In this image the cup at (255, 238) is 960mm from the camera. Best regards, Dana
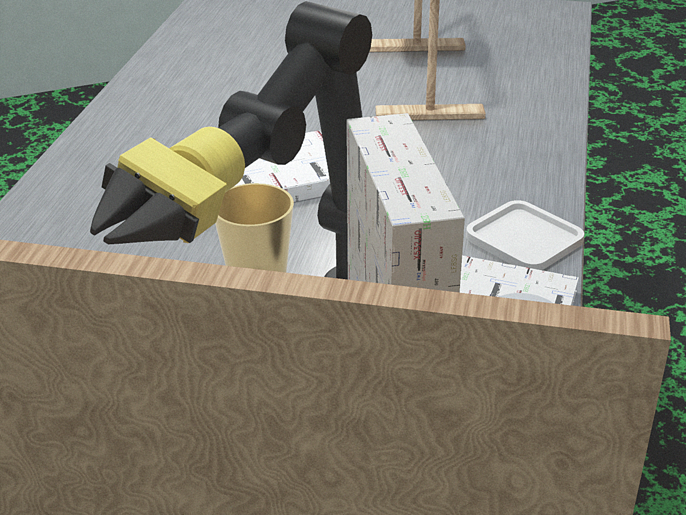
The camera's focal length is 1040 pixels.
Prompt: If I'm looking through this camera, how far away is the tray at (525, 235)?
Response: ~1098mm.

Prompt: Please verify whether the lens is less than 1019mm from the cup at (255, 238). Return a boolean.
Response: True

